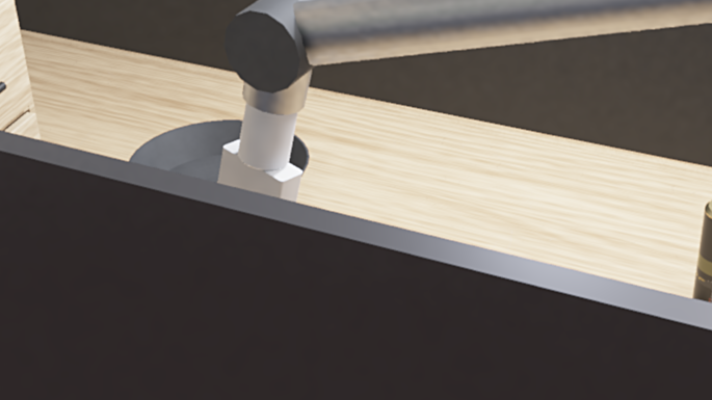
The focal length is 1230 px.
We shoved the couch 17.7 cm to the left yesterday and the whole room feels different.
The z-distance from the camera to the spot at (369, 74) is 185.1 cm.
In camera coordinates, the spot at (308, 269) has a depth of 63.8 cm.
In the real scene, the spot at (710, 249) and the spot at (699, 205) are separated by 26.7 cm, point to point.
